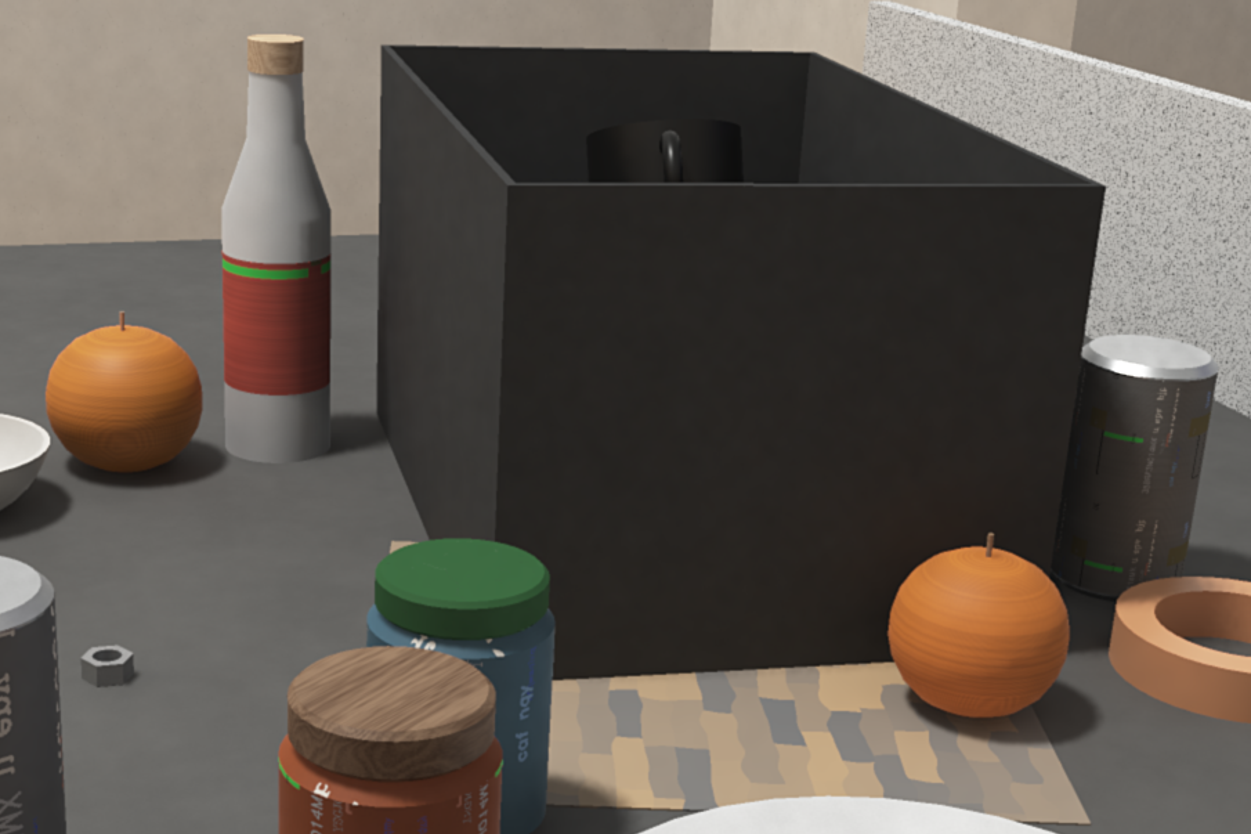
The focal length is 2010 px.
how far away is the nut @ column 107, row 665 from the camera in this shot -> Roughly 860 mm.
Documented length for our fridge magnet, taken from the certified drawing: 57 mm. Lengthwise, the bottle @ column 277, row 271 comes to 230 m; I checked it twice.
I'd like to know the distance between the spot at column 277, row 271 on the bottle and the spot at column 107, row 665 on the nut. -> Roughly 311 mm.
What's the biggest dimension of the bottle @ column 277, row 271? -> That 230 m doesn't fit this picture. I'd estimate 234 mm.
